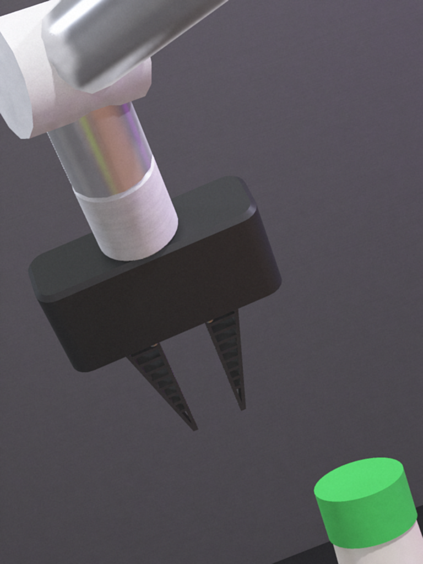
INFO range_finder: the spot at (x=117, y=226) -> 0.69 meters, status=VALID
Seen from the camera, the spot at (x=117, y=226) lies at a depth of 0.69 meters.
